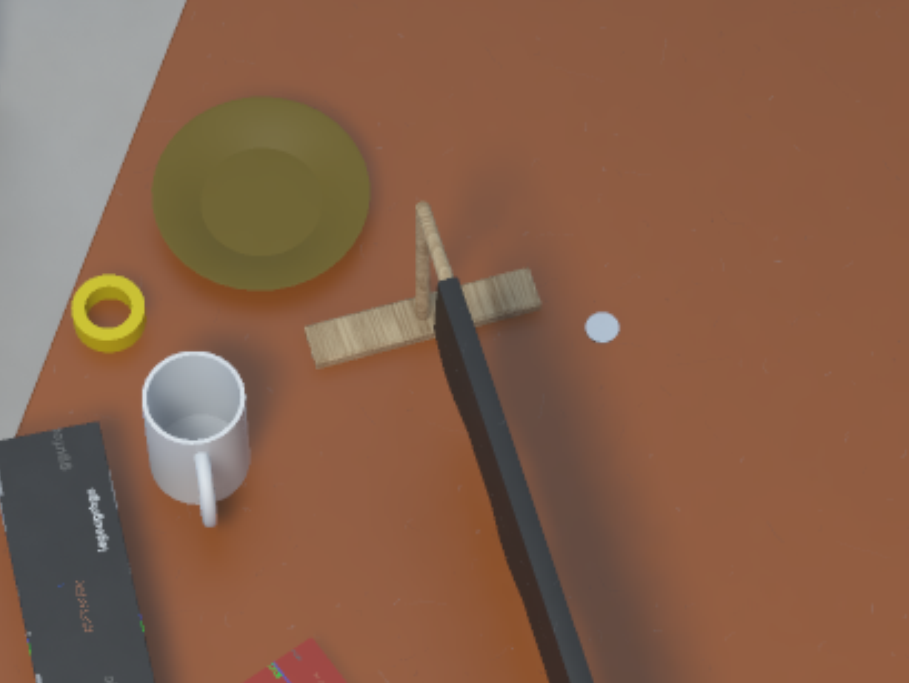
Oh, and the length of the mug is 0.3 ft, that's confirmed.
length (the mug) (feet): 0.3
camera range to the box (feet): 8
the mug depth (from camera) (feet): 8.3
